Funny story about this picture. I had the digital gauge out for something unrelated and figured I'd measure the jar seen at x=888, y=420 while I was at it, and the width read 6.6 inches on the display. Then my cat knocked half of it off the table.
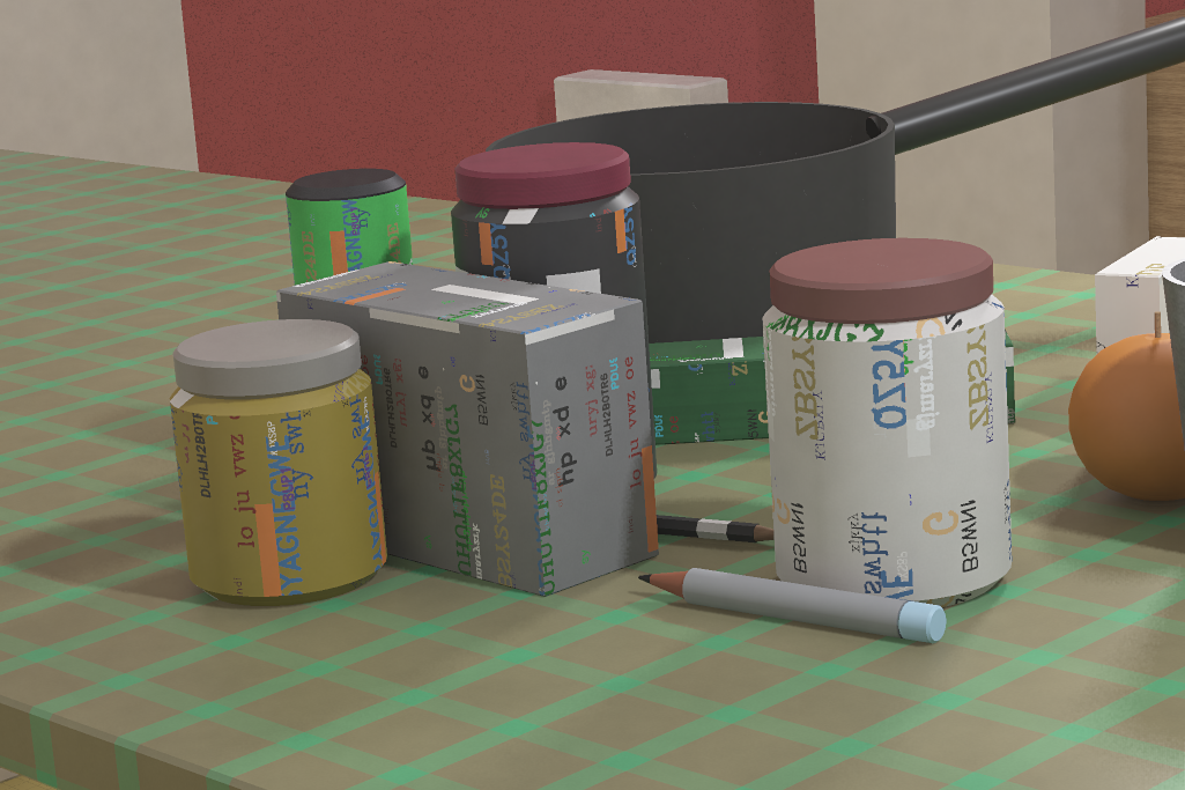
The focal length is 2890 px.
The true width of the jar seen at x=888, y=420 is 6.6 inches.
